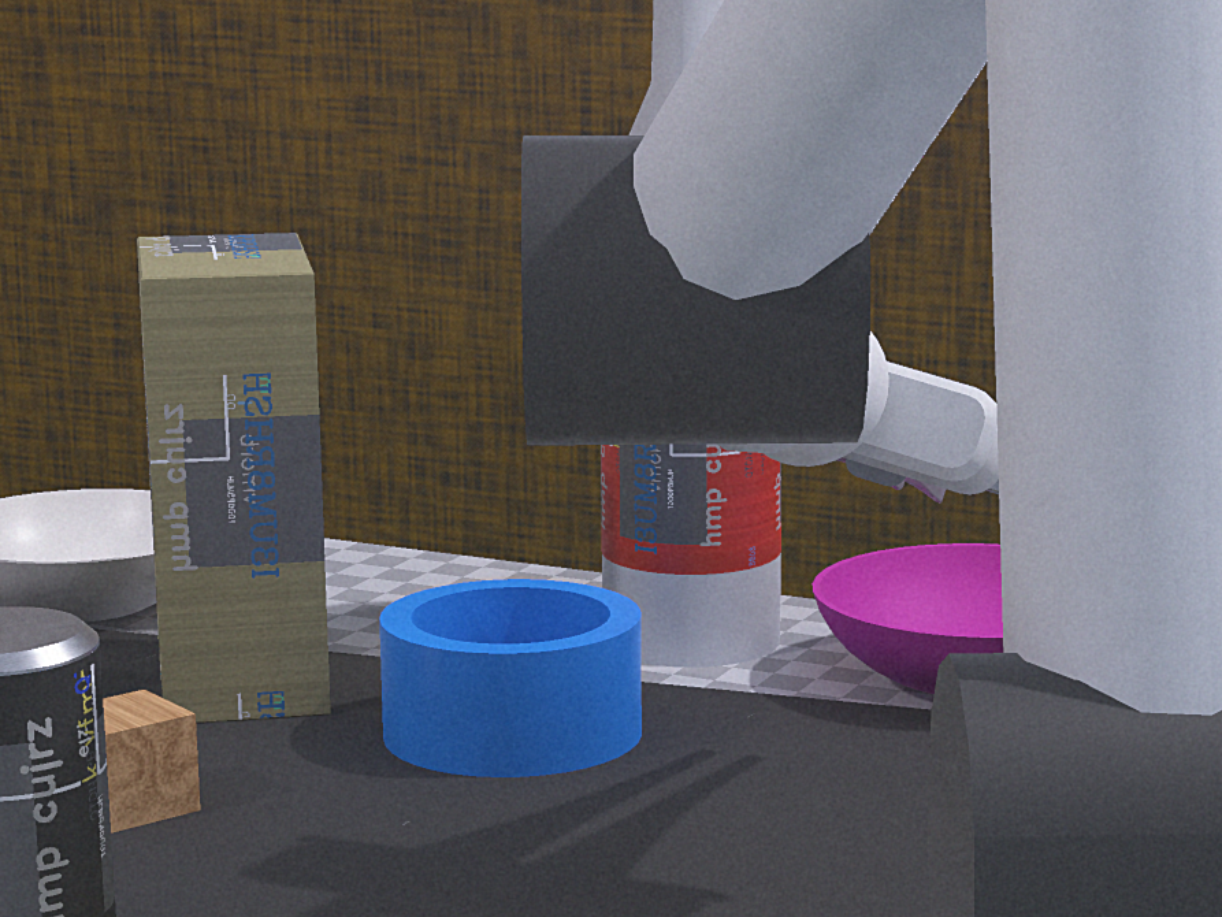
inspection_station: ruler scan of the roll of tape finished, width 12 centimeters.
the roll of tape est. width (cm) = 12
